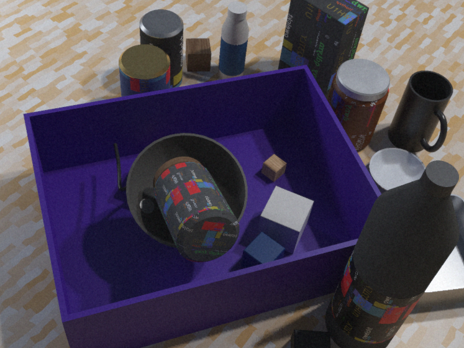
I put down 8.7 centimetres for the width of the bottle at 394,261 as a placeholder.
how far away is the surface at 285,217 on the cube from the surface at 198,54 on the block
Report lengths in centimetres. 35.3 centimetres.
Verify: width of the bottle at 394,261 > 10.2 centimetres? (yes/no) No.
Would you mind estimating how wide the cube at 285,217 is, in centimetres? 5.9 centimetres.
